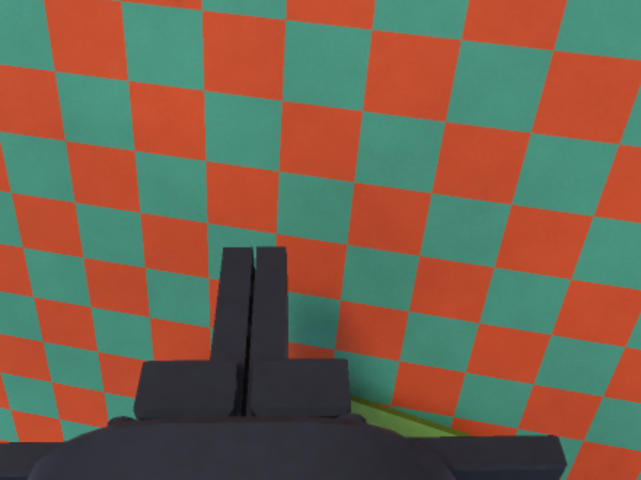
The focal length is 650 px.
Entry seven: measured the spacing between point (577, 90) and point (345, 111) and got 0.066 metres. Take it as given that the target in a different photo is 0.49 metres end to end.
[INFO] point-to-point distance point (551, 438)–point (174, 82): 0.145 metres
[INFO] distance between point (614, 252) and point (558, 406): 0.072 metres
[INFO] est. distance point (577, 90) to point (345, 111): 0.066 metres
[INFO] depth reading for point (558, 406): 0.249 metres
